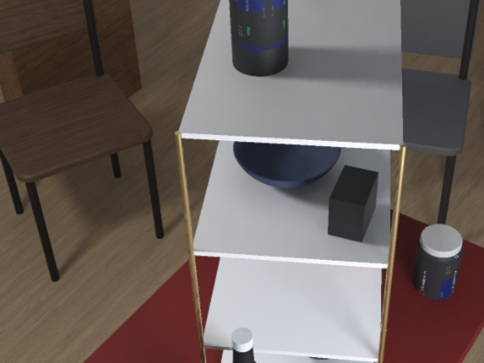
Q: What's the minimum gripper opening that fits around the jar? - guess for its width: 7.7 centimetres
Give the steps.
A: Distance ≈ 156.3 cm
Edges: (416, 258), (459, 264)
Apparent span = sqrt((459 - 416)^2 + (264 - 258)^2) = 43 px
Focal length ≈ 830 px
Real span = distance * apparent span / focal length = 156.3 * 43 / 830 = 8.1 cm
